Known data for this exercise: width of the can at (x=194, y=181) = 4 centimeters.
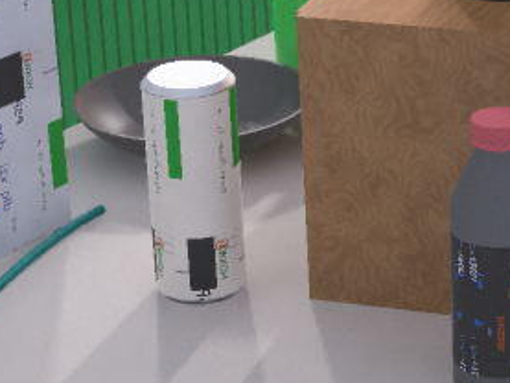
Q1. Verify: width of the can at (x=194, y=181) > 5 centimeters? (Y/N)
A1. N

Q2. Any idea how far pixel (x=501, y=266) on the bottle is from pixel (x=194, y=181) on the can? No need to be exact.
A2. 16 centimeters

